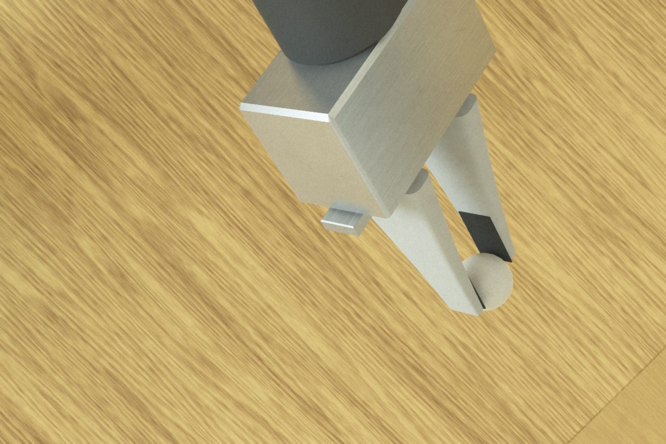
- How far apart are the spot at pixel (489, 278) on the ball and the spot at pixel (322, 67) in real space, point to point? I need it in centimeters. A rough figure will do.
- Approximately 15cm
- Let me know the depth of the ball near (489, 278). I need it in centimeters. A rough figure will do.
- Approximately 52cm
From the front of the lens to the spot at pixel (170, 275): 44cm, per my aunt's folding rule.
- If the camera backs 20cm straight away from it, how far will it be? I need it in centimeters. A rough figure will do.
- 64cm
